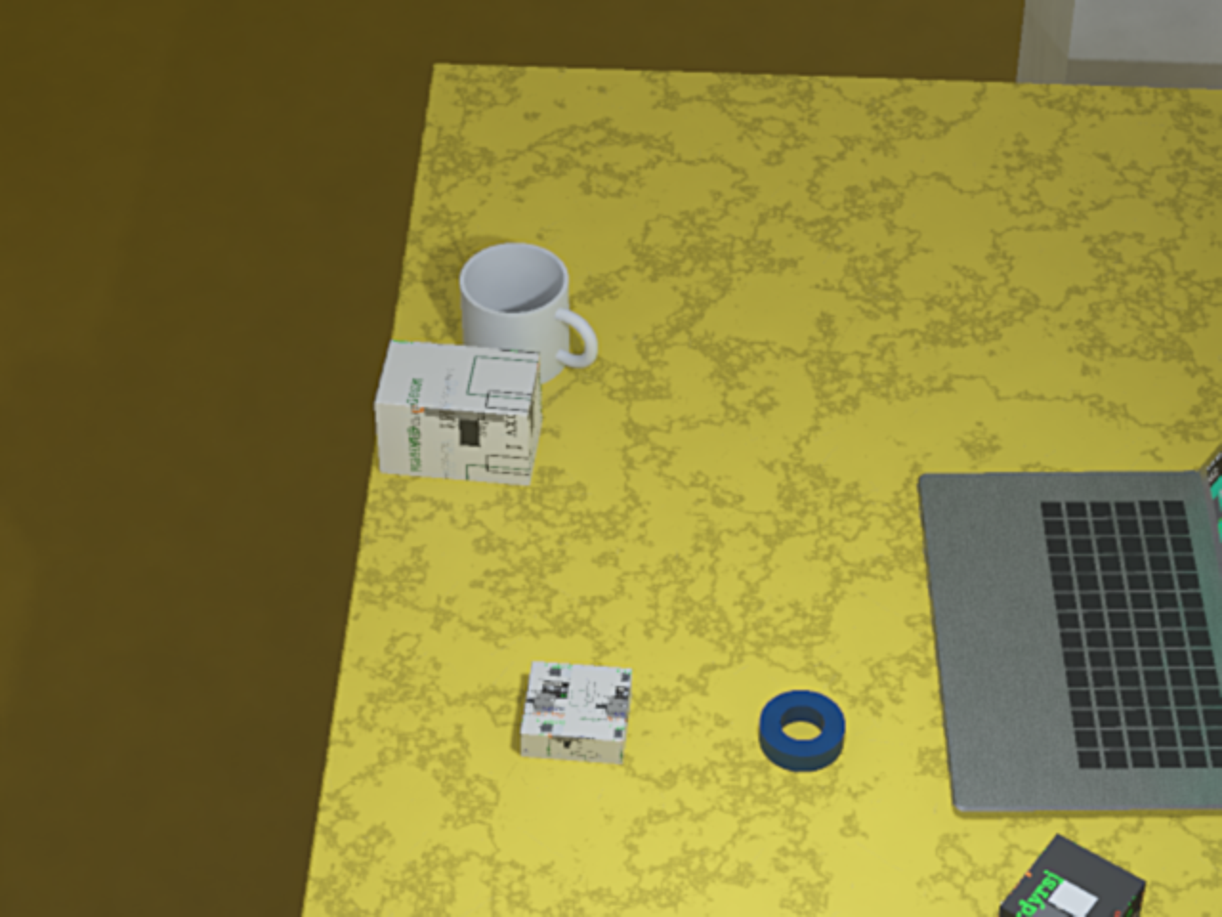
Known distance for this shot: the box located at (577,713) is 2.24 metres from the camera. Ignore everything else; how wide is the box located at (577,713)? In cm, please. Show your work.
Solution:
Depth ≈ 224.0 cm, as given
Edges: (525, 708), (628, 716)
Apparent size = sqrt((628 - 525)^2 + (716 - 708)^2) = 103 px
Focal length ≈ 3110 px
Physical size = depth * apparent size / focal length = 224.0 * 103 / 3110 = 7.4 cm
